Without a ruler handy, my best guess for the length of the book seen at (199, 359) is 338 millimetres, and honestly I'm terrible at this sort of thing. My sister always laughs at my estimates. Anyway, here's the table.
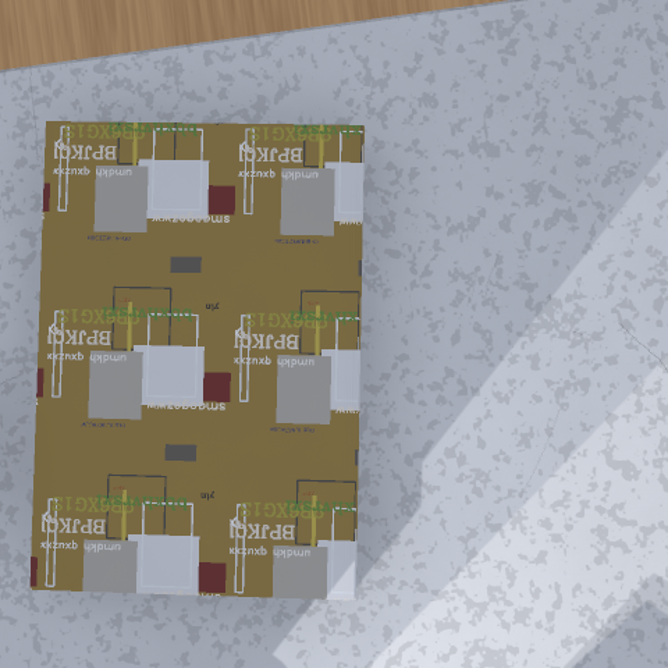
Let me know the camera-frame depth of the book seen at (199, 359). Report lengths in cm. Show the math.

Physical size ≈ 21.6 cm
Opposite edges: (192, 595), (207, 123)
Size in pixels = √((207 - 192)² + (595 - 123)²) = 472 px
Focal length ≈ 1200 px
Distance = focal length · physical size / size in pixels = 1200 · 21.6 / 472 = 54.9 cm
